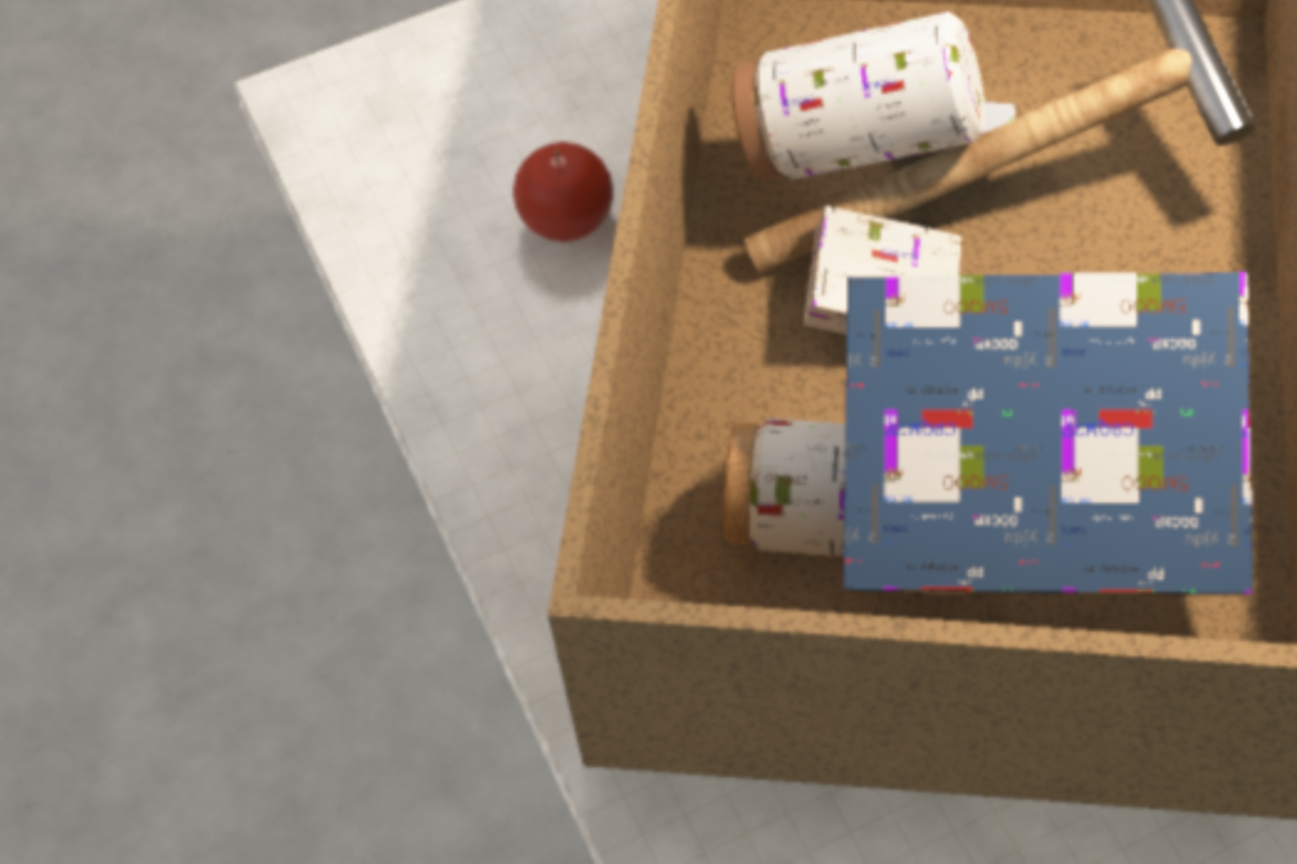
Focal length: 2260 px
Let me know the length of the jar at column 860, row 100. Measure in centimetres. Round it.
15 cm
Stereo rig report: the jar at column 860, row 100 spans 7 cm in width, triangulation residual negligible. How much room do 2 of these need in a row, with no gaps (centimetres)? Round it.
14 cm
